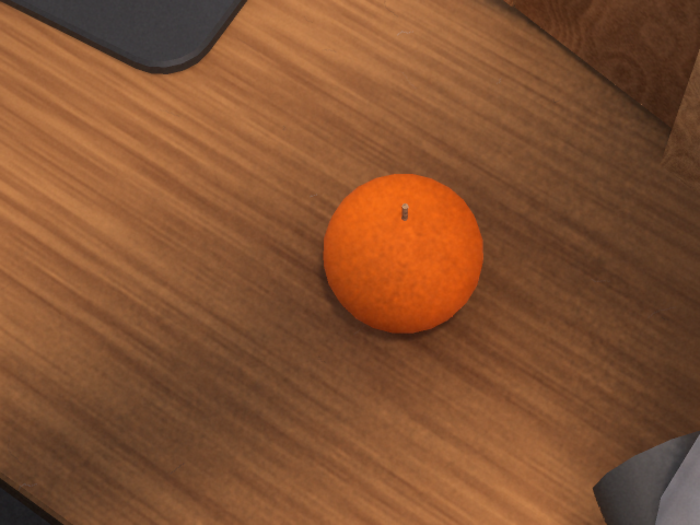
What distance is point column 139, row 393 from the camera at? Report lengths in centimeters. It's roughly 64.4cm from the lens.
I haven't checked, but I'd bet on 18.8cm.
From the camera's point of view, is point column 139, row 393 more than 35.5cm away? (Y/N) Y.
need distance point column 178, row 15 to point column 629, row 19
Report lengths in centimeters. Somewhere around 21.6cm.
